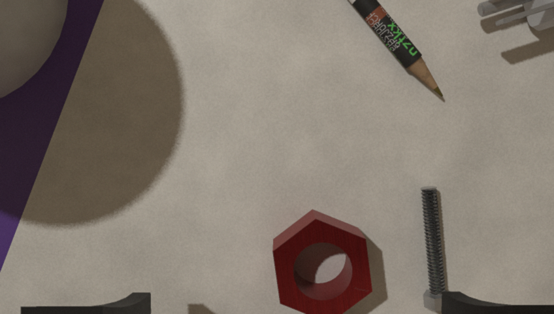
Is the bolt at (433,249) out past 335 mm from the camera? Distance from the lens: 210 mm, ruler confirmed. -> No
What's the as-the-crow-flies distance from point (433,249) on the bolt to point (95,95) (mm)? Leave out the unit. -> 162
